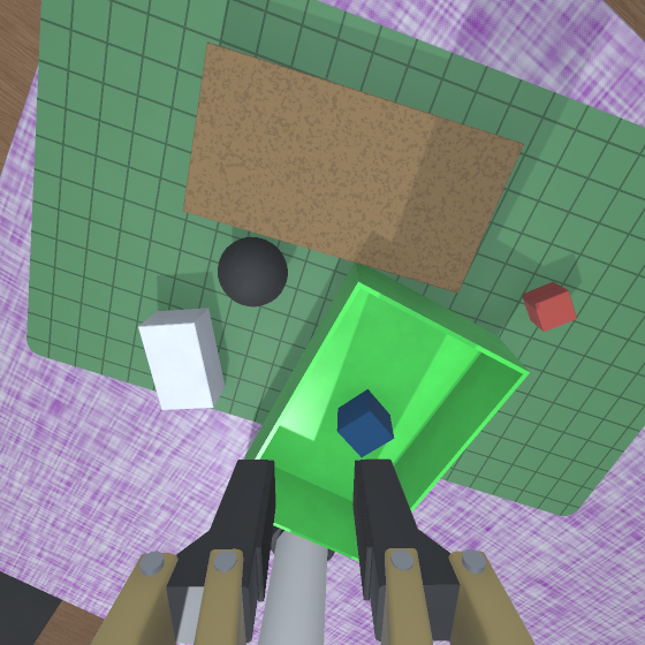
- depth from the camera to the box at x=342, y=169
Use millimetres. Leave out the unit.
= 325
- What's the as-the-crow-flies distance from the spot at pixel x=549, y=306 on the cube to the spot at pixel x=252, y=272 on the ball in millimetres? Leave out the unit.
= 277
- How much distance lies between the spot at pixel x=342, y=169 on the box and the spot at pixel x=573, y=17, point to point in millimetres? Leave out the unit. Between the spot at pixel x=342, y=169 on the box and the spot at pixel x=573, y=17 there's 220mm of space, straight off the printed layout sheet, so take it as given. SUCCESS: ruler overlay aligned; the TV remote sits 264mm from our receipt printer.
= 220
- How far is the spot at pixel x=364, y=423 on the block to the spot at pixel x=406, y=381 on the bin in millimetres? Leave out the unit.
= 70
